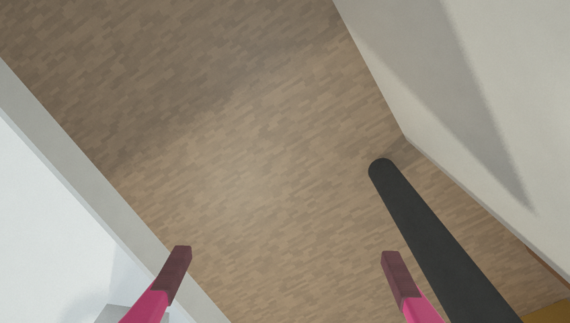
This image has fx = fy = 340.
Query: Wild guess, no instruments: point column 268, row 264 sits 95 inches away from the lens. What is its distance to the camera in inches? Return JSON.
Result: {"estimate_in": 49.6}
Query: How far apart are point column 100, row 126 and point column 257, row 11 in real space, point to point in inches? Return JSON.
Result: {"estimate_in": 24.3}
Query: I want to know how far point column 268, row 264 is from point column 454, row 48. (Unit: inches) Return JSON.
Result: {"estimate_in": 41.1}
